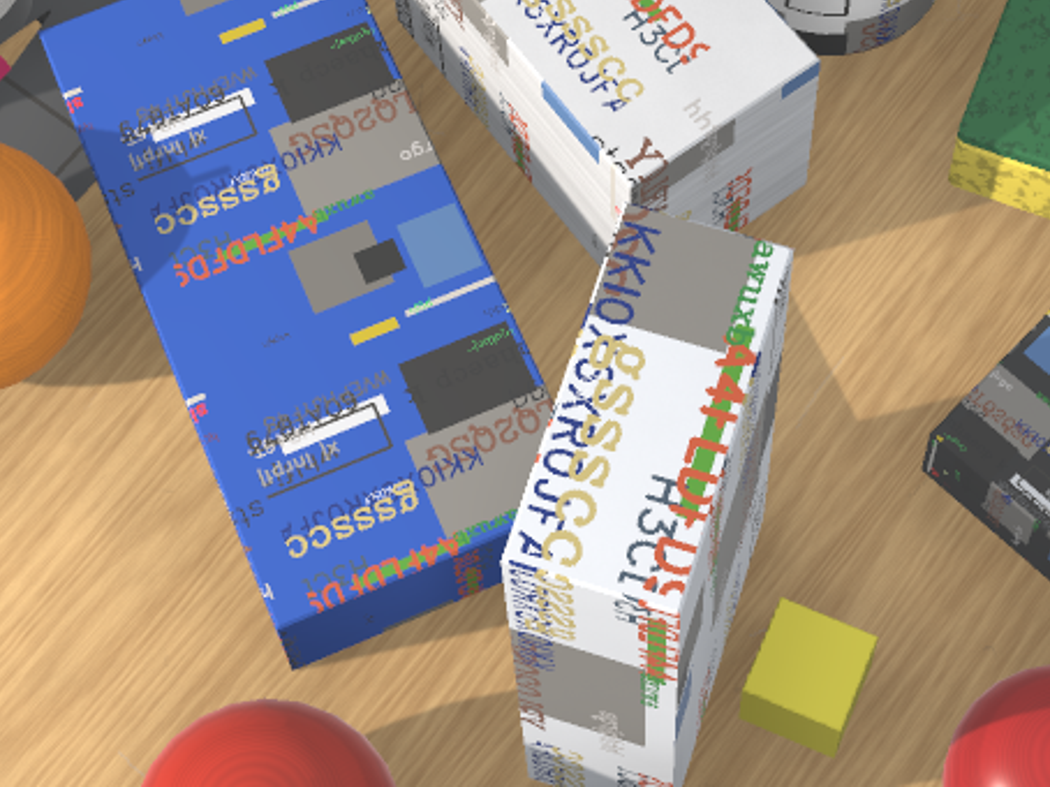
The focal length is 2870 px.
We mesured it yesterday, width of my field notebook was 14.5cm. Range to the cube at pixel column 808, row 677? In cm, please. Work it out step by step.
Physical size ≈ 2.7 cm
Opposite edges: (758, 657), (856, 697)
Size in pixels = √((856 − 758)² + (697 − 657)²) = 106 px
Distance = focal length × physical size / size in pixels = 2870 × 2.7 / 106 = 73.1 cm
